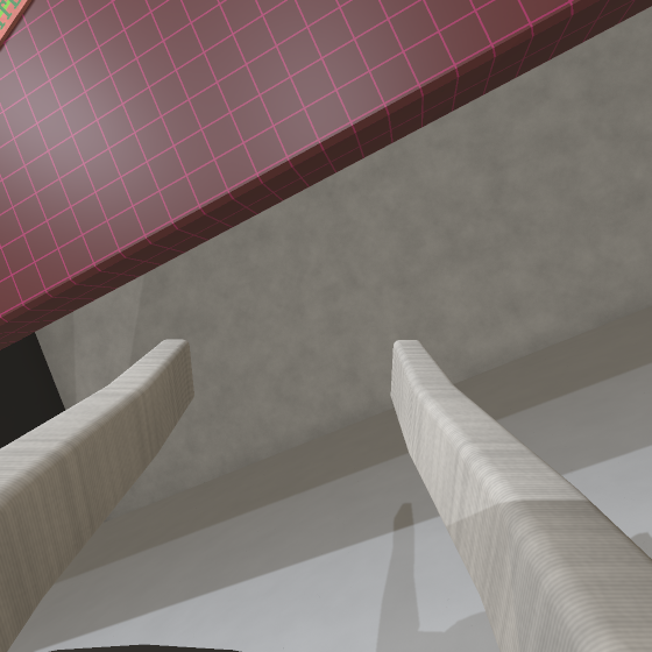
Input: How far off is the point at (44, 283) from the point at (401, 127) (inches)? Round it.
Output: 6 inches
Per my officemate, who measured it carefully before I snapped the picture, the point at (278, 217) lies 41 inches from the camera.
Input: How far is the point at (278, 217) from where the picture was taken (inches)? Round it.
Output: 41 inches
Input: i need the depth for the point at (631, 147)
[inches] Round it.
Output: 35 inches
